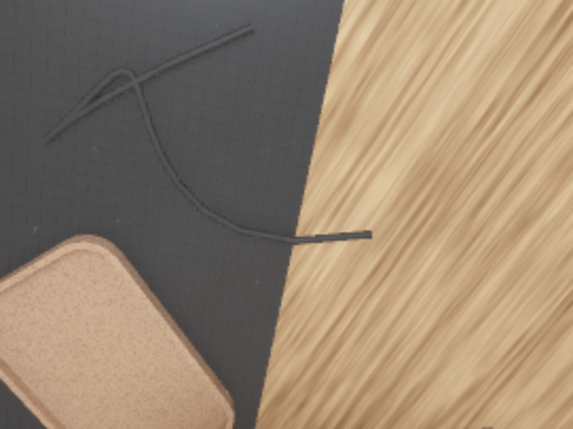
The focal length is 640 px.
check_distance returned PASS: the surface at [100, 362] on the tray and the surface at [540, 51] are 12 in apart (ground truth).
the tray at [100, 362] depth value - 15 in
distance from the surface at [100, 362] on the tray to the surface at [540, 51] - 12 in
